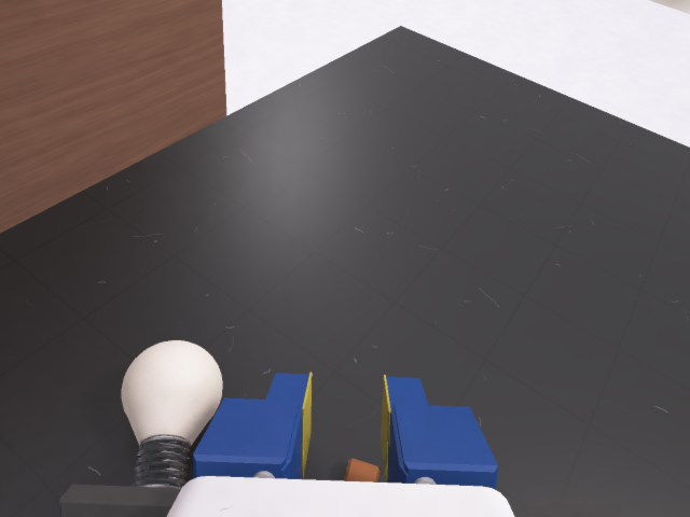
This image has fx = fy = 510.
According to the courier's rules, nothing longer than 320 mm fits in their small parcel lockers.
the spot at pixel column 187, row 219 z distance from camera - 273 mm
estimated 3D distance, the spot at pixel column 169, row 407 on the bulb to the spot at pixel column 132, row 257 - 105 mm
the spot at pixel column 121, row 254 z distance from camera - 251 mm
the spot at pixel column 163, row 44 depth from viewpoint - 579 mm
